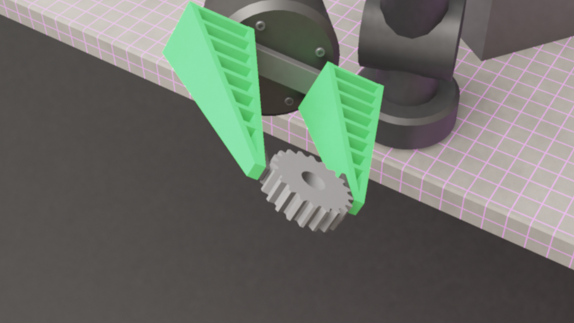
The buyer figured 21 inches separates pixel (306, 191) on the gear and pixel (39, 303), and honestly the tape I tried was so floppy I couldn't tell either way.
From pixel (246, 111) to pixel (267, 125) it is 16 inches.
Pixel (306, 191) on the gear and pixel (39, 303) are 56 inches apart.
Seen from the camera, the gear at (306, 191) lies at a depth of 13 inches.
